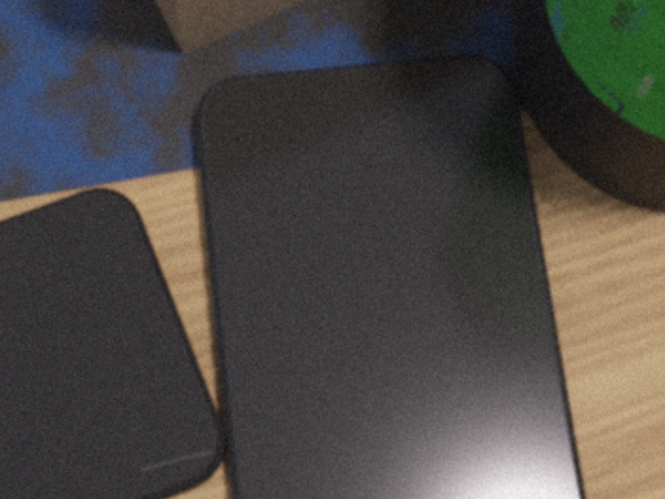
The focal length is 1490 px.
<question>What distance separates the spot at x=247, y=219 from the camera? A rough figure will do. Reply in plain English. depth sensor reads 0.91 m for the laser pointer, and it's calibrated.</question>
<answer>About 0.33 m from the camera.</answer>
